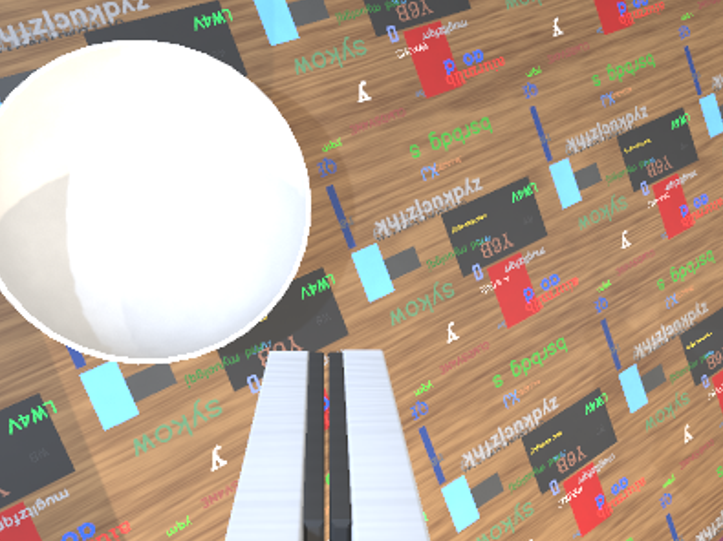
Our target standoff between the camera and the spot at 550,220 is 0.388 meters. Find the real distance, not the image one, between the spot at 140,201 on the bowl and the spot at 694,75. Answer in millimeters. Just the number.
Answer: 570
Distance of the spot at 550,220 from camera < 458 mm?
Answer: No
